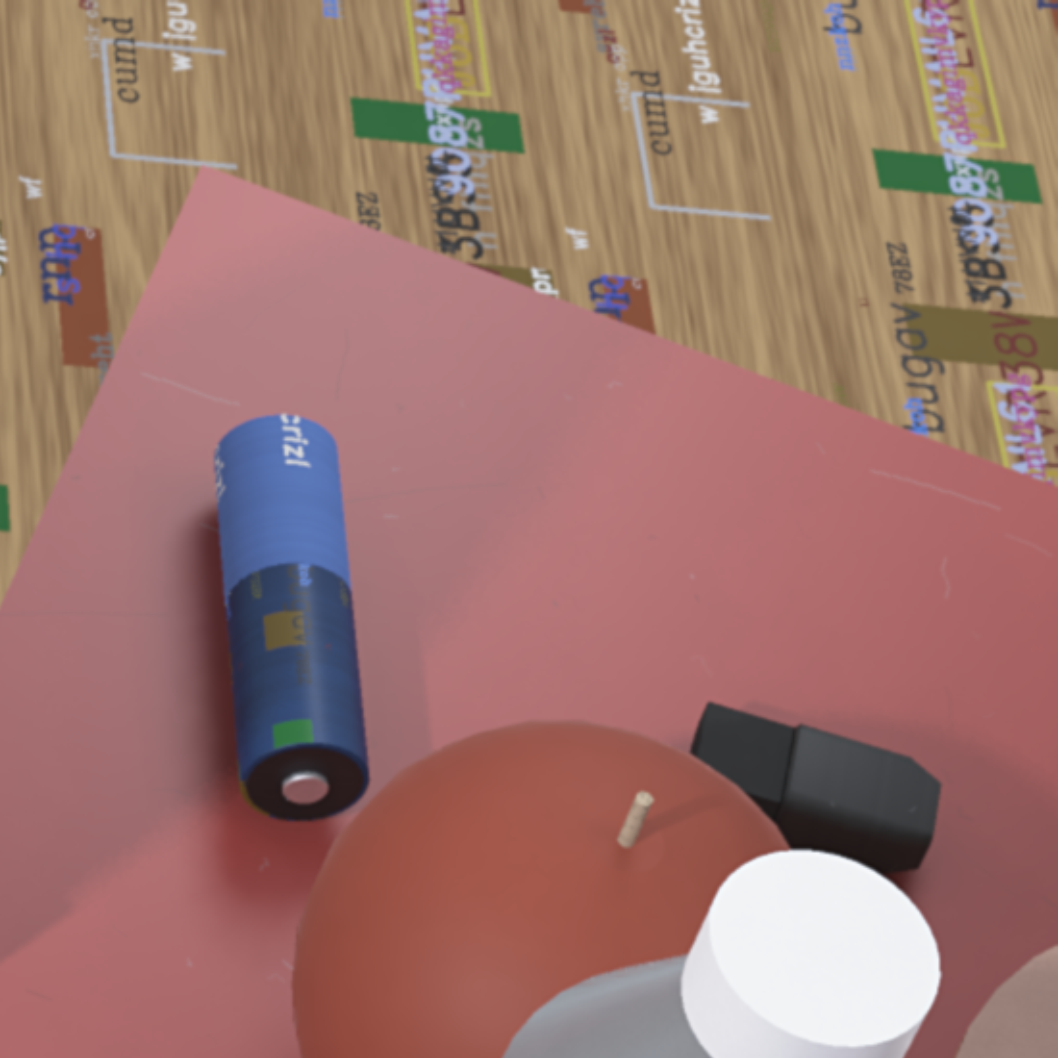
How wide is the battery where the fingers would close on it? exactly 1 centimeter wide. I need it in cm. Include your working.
Actual size ≈ 1.0 cm (your figure)
No estimate is needed, so the answer is 1.0 cm.
